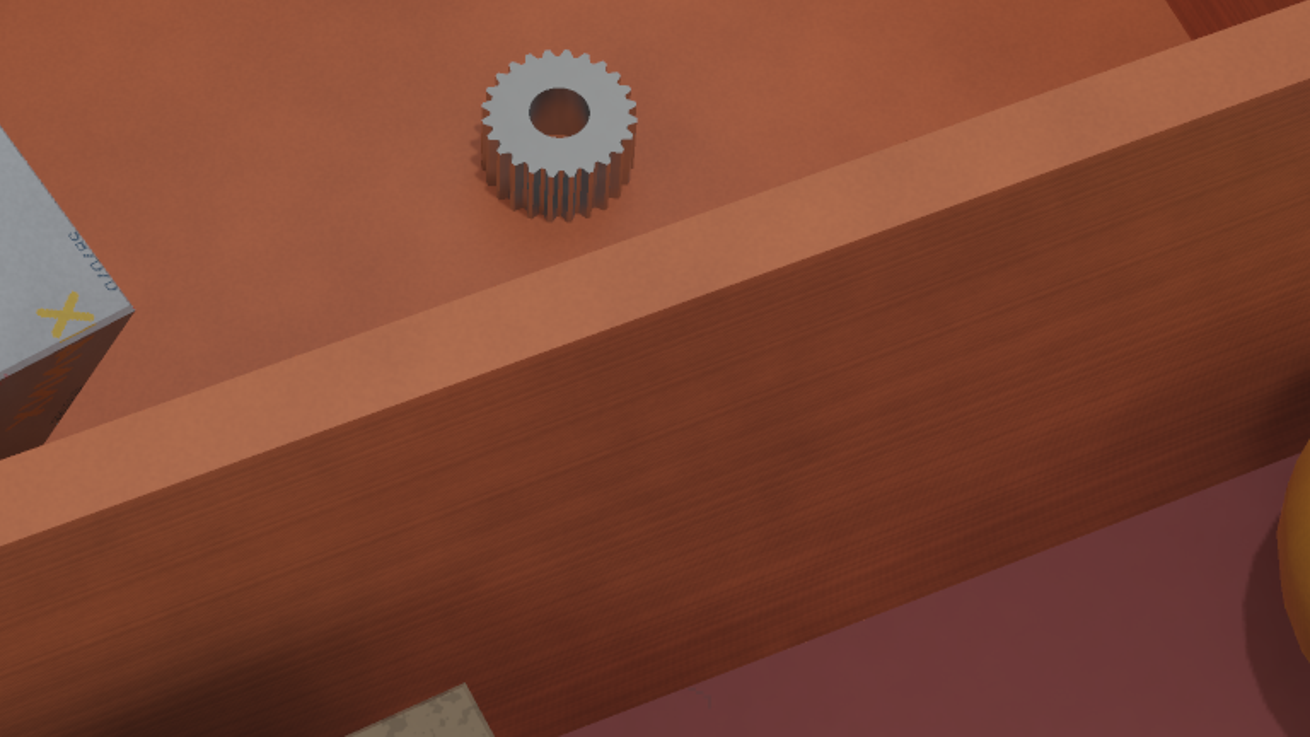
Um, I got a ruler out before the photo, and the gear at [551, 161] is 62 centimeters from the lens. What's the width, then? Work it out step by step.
Distance = 62.0 cm (your figure)
Edges: (481, 136), (635, 136)
Apparent size = 635 − 481 = 154 px
Focal length ≈ 3700 px
True size = distance × apparent size / focal length = 62.0 × 154 / 3700 = 2.6 cm
